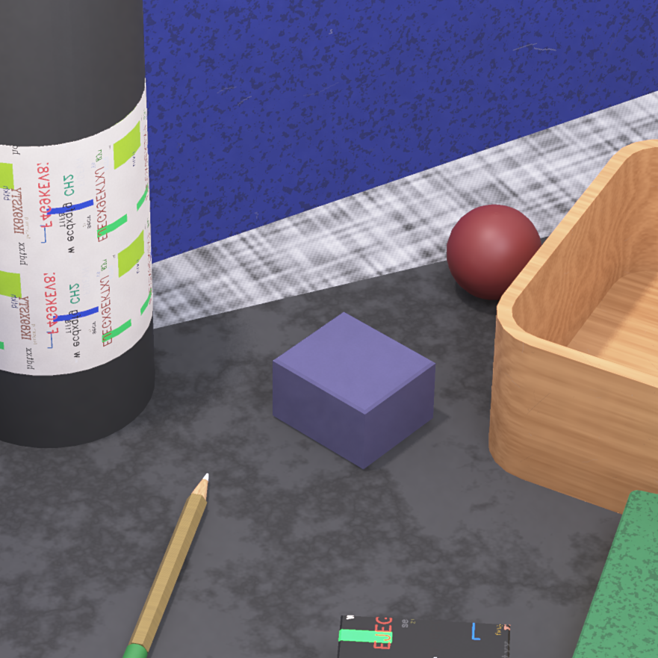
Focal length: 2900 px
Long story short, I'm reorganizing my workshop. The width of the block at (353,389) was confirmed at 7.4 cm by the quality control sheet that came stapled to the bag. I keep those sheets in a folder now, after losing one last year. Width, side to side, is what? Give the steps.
Physical size ~ 7.4 cm (as stated)
Answer: 7.4 cm
